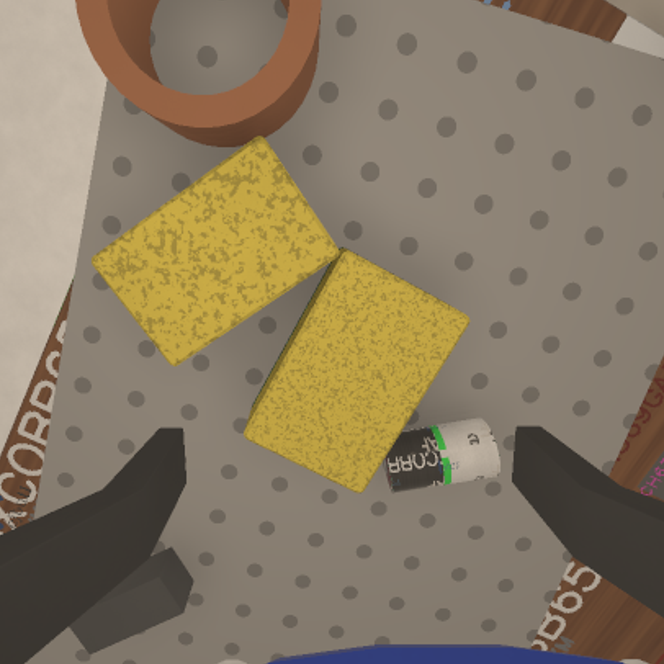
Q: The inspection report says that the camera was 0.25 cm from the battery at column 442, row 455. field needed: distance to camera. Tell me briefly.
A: 0.25 cm can't be right. It looks like about 23.9 cm.
